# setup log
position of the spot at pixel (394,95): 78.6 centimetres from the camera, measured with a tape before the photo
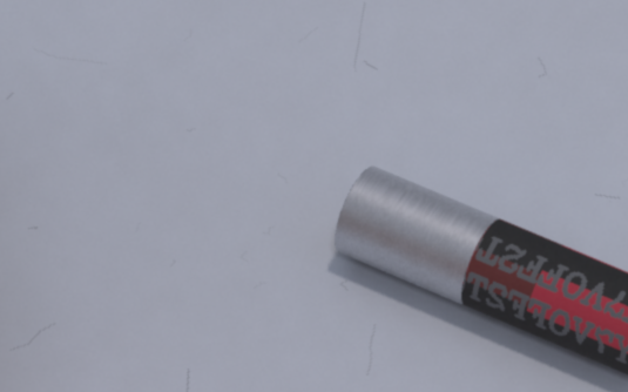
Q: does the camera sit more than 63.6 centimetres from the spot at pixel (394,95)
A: yep
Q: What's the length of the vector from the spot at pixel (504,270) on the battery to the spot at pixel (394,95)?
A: 6.5 centimetres
